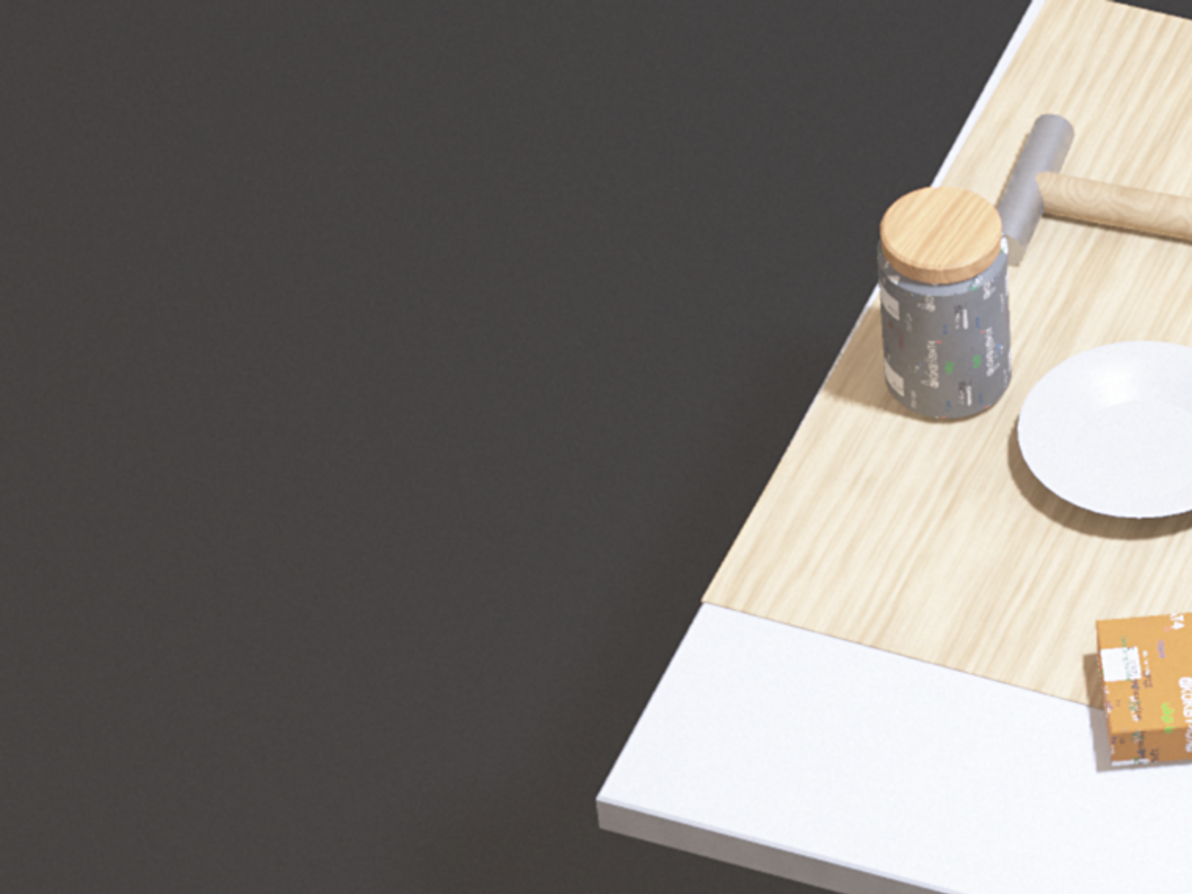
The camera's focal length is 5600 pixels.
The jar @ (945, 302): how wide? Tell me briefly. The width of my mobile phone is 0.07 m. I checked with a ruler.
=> Looks like 0.07 m.
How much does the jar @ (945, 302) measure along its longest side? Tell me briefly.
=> 0.14 m or so.
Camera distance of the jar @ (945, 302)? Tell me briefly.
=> 3.21 m.
